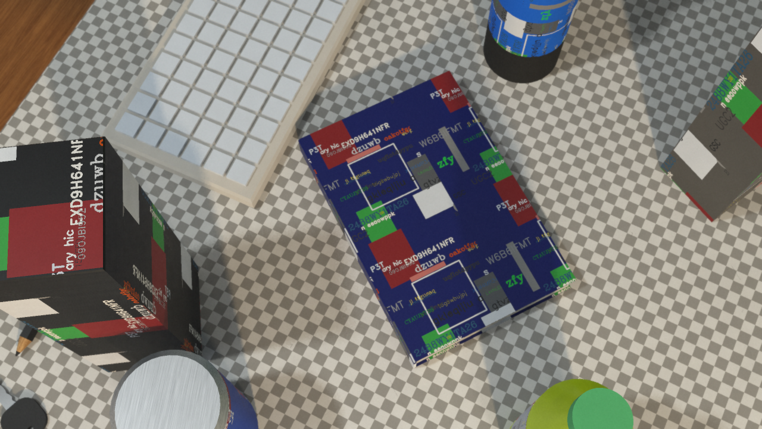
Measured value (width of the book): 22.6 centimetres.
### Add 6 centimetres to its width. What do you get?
Going by the figure you gave, it's 28.6 centimetres.

